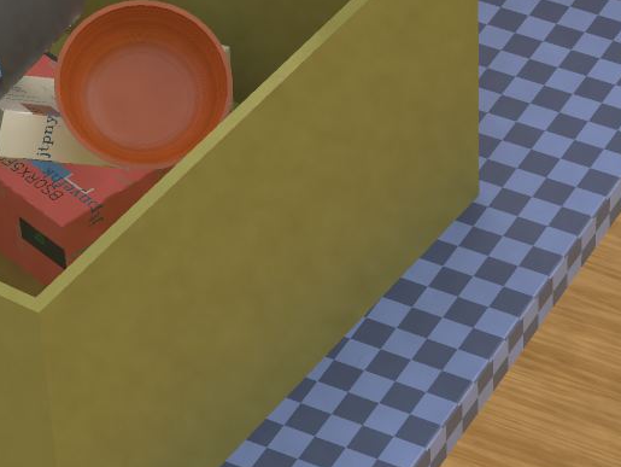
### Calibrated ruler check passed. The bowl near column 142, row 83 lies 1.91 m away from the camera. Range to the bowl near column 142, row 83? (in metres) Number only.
1.91

